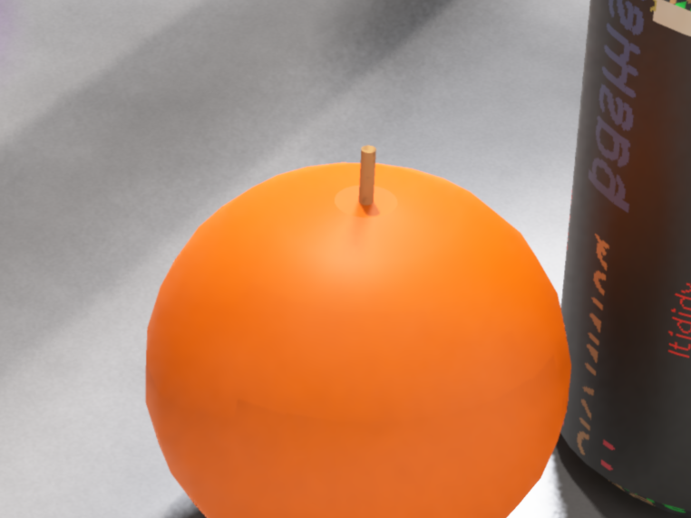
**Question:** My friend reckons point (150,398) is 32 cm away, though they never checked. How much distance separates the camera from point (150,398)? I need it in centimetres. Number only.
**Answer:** 50.7

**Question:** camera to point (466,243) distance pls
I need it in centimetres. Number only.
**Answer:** 49.3

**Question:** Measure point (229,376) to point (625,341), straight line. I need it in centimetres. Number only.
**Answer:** 7.8

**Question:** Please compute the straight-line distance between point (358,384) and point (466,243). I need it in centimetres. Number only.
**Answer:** 3.3

